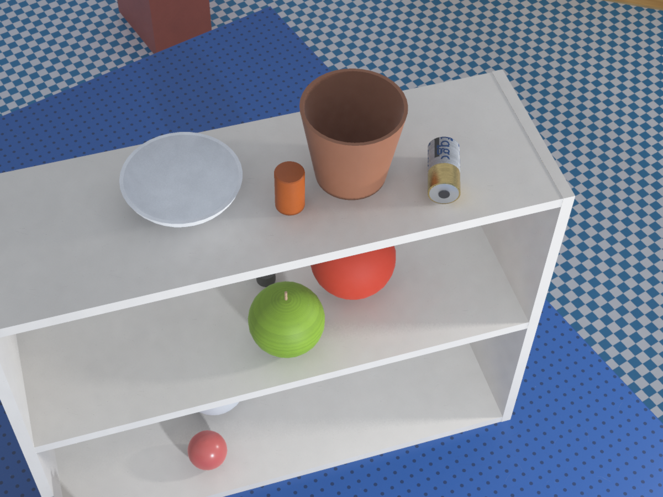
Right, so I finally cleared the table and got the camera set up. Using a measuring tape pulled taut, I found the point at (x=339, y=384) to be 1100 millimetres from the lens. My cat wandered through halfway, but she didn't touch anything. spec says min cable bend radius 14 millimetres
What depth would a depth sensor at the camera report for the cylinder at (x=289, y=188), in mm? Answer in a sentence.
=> The camera is 786 millimetres from the cylinder at (x=289, y=188).
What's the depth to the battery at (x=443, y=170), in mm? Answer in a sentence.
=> It's 809 millimetres away.
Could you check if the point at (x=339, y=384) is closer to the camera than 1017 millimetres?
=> no
